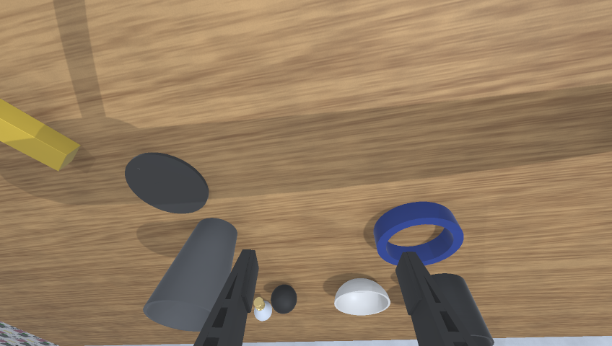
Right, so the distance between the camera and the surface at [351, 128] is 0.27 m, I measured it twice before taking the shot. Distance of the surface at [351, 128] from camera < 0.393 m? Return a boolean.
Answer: true
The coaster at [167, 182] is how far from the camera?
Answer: roughly 0.326 m
